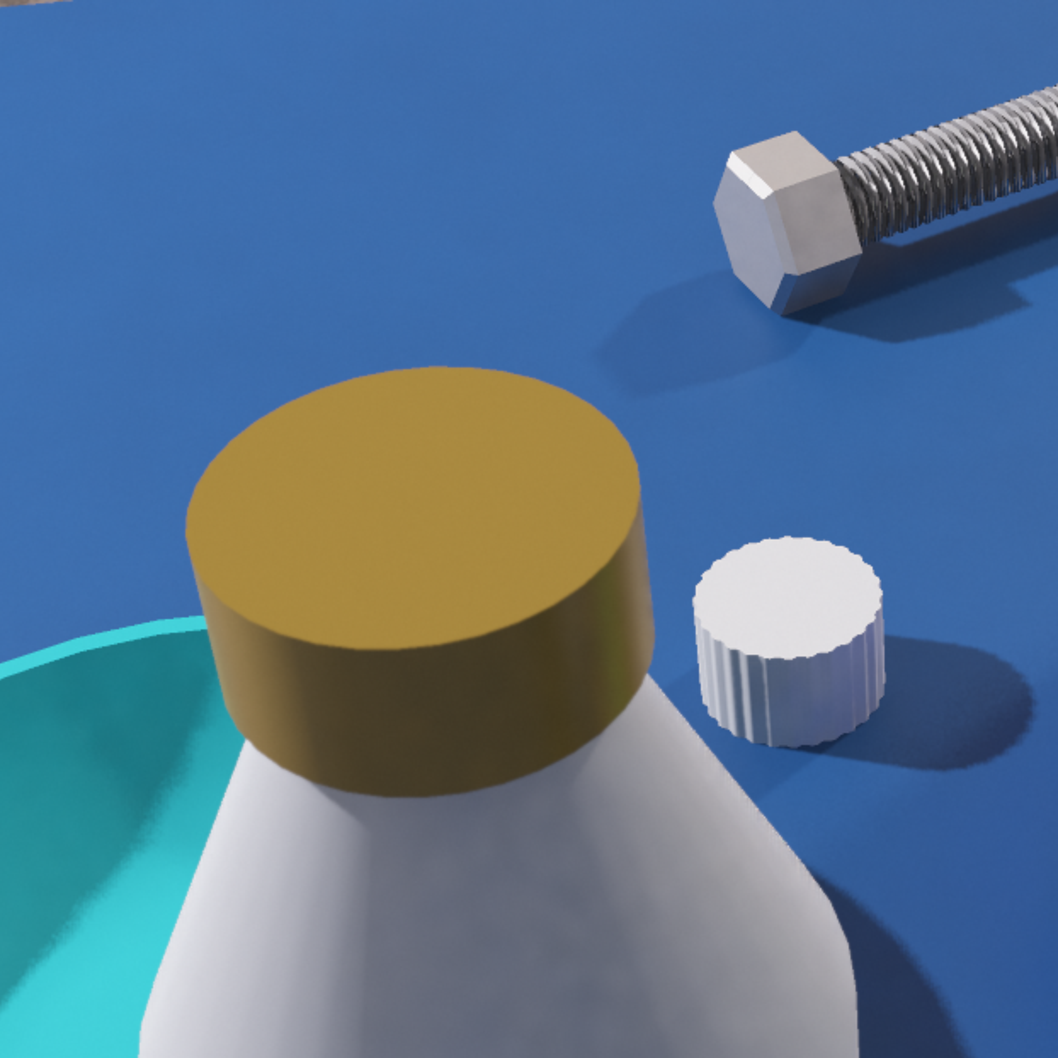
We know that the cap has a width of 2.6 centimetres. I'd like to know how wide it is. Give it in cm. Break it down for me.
Real size = 2.6 cm (as stated)
So the width is 2.6 cm.
